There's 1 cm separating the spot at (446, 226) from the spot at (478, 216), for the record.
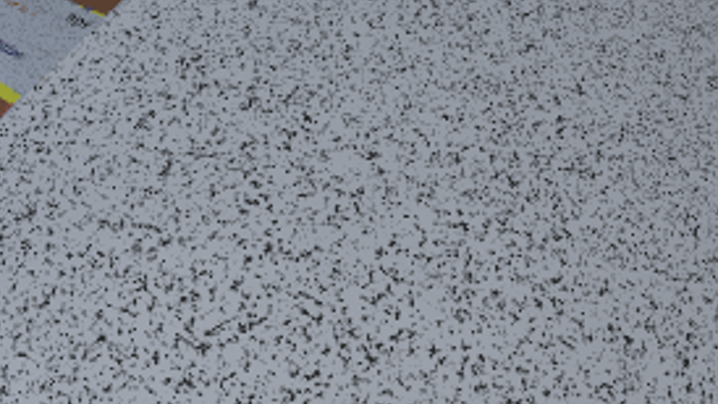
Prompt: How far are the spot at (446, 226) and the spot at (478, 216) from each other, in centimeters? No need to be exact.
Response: 1 cm

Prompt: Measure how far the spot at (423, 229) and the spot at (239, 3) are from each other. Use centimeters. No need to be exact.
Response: 10 cm

